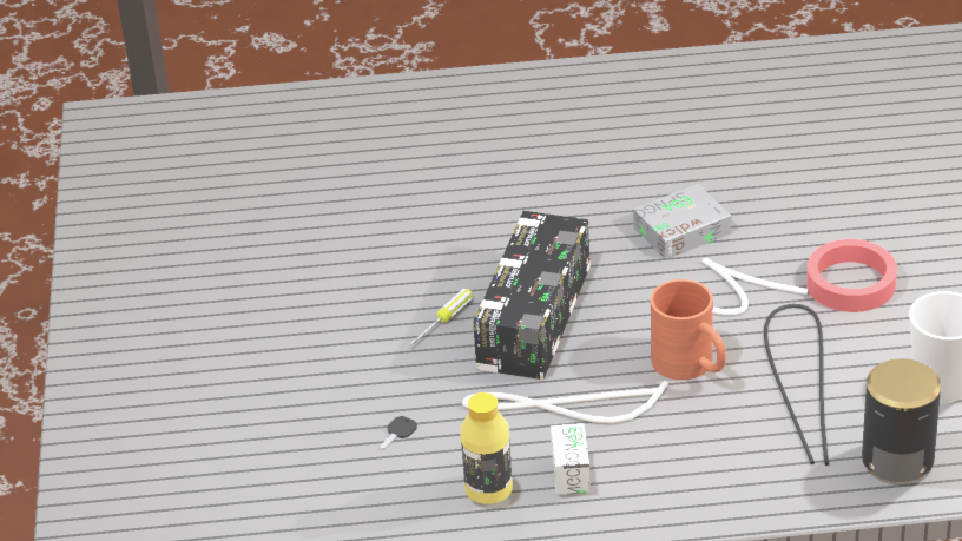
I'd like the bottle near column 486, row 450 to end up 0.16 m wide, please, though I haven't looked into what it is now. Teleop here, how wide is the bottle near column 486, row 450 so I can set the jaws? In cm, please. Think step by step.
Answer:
Depth: about 254.2 cm
Endpoints: (462, 449), (509, 446)
Size in pixels = sqrt((509 - 462)^2 + (449 - 446)^2) = 47 px
Focal length: about 2550 px
Real size = depth * size in pixels / focal length = 254.2 * 47 / 2550 = 4.7 cm
